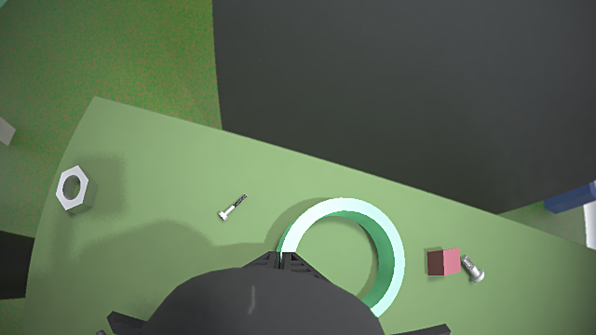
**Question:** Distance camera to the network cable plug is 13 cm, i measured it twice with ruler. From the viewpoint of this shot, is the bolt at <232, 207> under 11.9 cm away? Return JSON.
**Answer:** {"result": false}

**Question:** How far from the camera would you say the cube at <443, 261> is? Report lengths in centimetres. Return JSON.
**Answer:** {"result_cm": 17.6}

